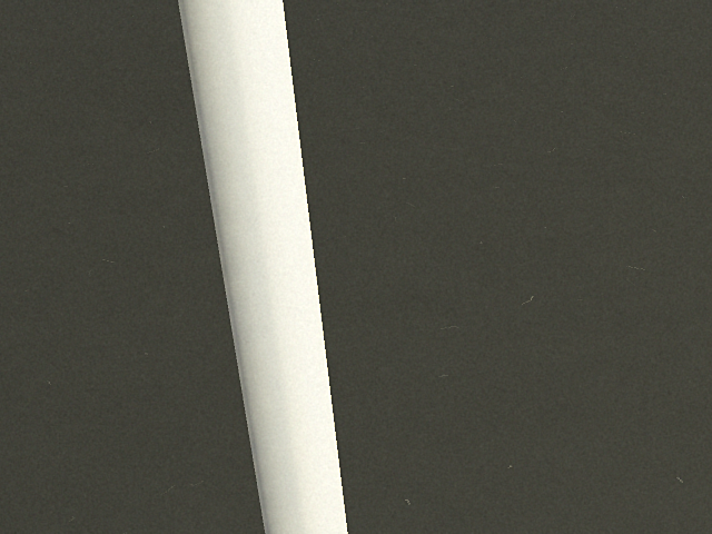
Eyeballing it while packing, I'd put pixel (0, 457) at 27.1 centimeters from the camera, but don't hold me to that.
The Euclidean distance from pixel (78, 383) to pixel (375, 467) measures 21.2 centimeters.
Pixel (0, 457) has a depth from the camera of 70.2 centimeters.
